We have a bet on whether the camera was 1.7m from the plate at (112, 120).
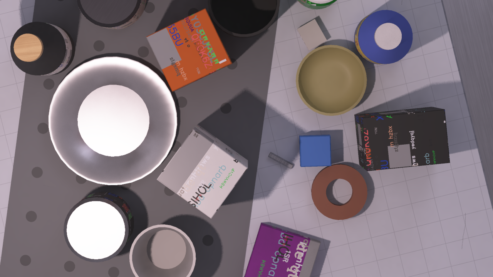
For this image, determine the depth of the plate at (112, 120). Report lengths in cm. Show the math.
Actual size ≈ 15.1 cm
Edge pixels: (52, 100), (173, 141)
Size in pixels = √((173 − 52)² + (141 − 100)²) = 128 px
Focal length ≈ 1960 px
Depth = focal length × actual size / size in pixels = 1960 × 15.1 / 128 = 231.2 cm
